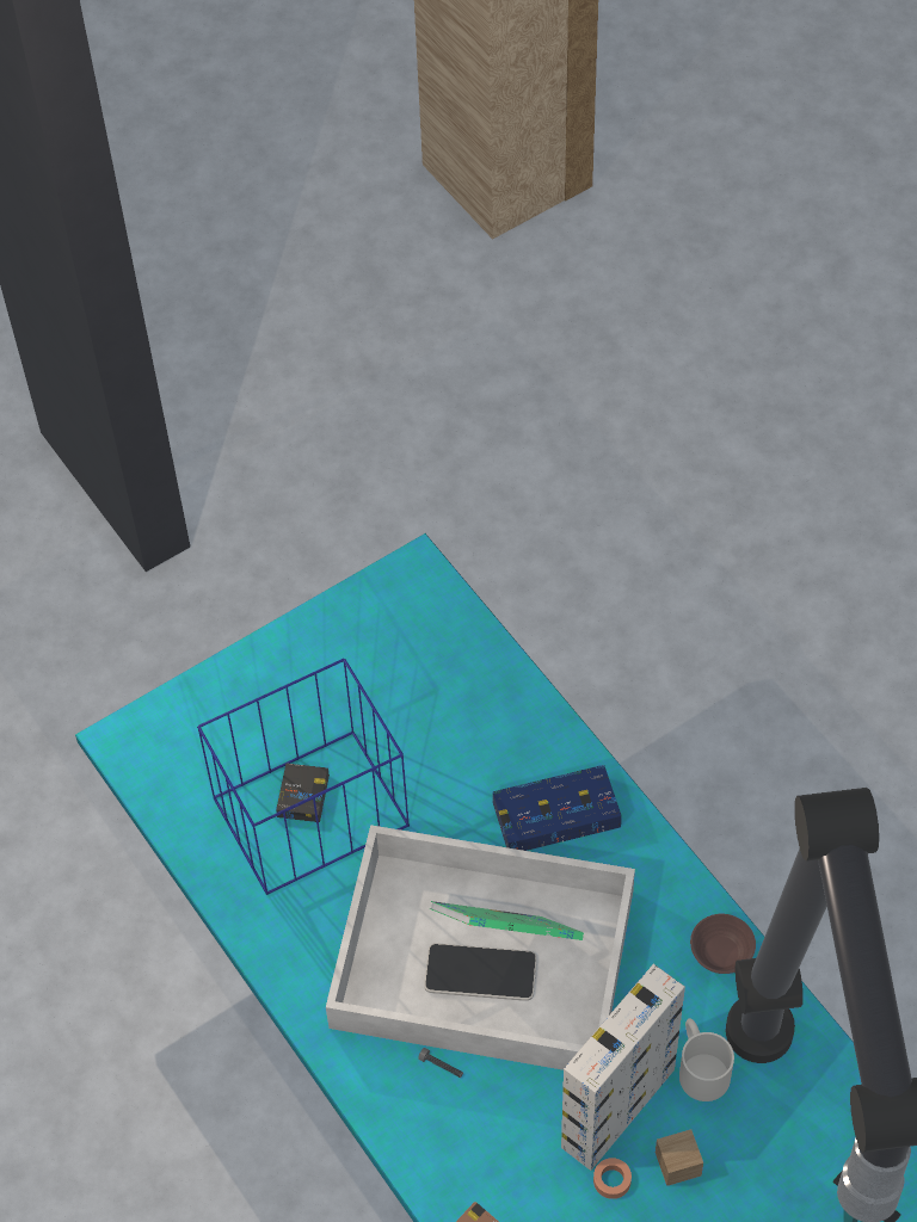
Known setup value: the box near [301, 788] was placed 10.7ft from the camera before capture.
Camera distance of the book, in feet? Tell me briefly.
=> Depth: 9.9ft.
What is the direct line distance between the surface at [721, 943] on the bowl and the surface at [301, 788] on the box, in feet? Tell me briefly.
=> Straight line: 1.9ft.
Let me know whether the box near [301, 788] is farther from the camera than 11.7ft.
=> No.
